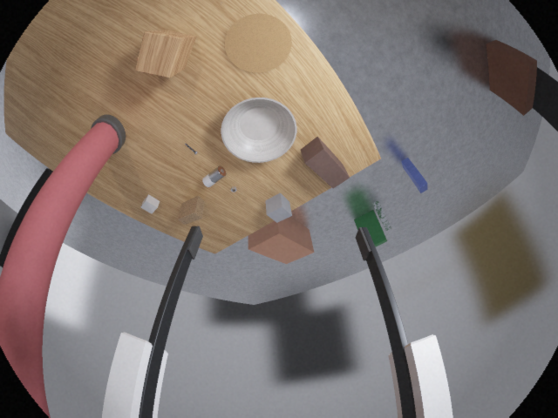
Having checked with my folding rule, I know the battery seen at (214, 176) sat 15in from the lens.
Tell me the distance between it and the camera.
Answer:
15in
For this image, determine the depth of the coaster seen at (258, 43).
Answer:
Approx. 8.2in
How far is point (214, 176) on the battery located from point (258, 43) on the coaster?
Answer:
Approx. 10.5in
